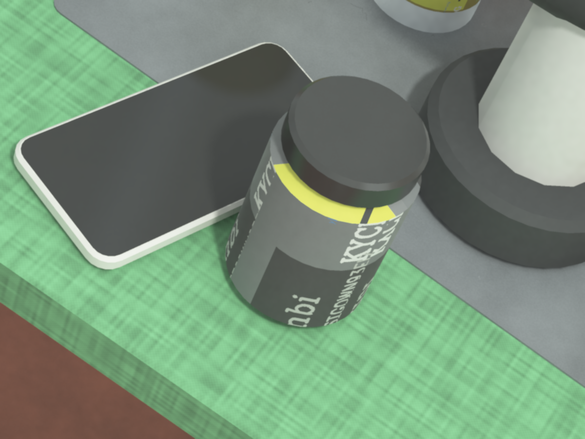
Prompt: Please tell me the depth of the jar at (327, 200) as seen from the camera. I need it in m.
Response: Around 0.708 meters

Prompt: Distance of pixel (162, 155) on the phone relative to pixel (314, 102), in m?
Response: Around 0.107 meters

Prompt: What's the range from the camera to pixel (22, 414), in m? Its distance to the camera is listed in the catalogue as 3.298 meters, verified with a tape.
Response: 3.298 meters

